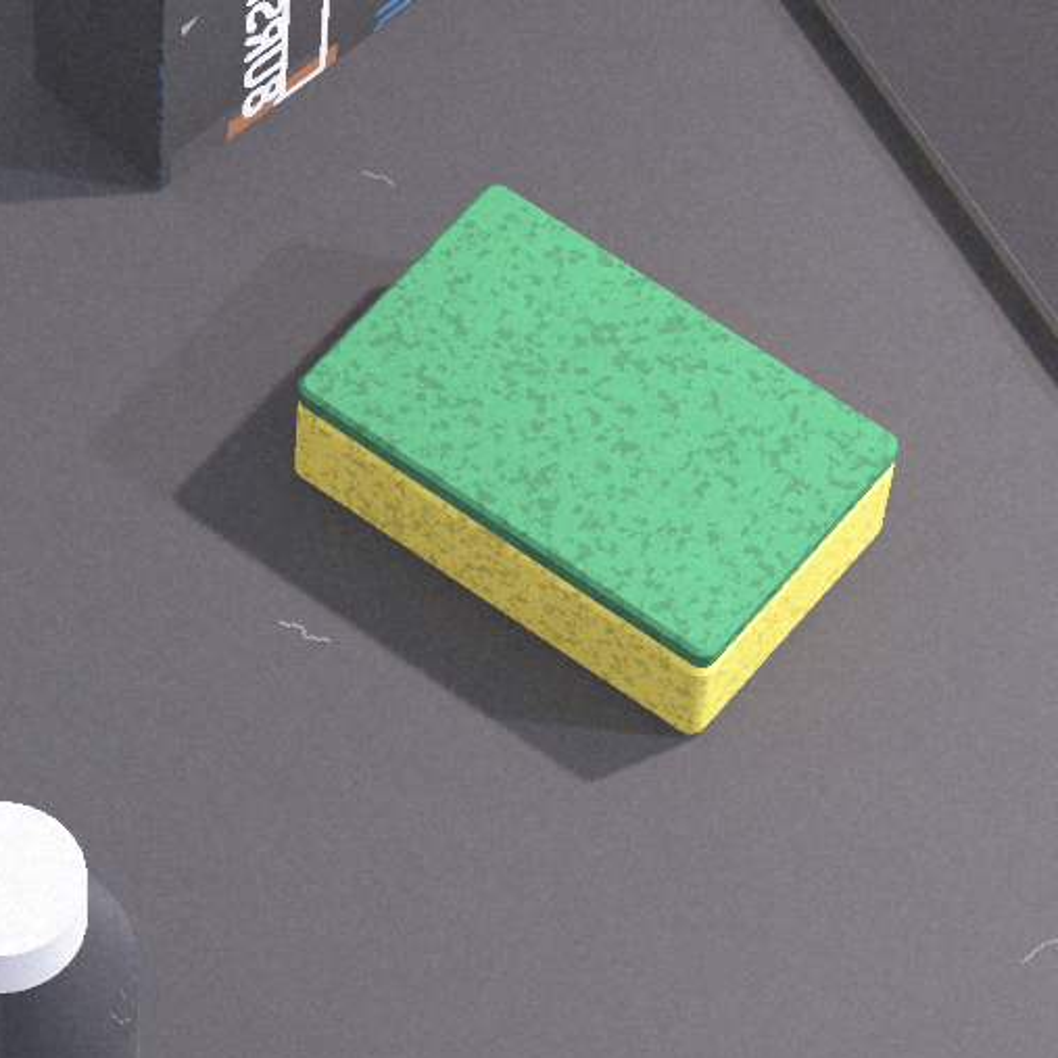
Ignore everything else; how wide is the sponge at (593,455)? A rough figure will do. Maybe 7 cm.
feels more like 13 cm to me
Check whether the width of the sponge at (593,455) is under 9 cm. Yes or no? yes
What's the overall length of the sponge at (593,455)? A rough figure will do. It measures roughly 10 cm.
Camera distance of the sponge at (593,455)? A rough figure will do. It's about 114 cm away.
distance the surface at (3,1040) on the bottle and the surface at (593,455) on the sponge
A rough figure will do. About 19 cm.
